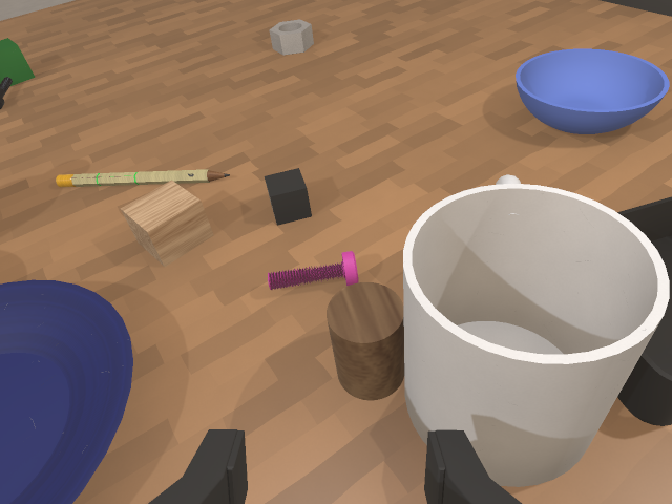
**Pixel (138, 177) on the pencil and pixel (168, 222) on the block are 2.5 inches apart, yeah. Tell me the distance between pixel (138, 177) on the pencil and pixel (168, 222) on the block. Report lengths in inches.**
2.5 inches

